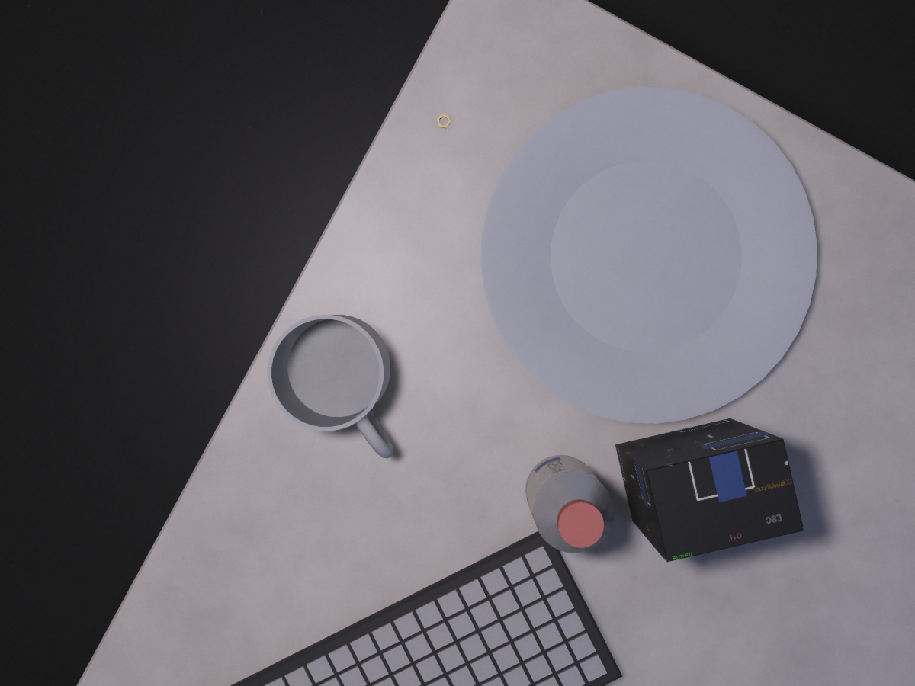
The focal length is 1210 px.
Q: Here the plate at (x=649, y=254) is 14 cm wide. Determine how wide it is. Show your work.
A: Physical size ≈ 14.0 cm (as stated)
Answer: 14.0 cm
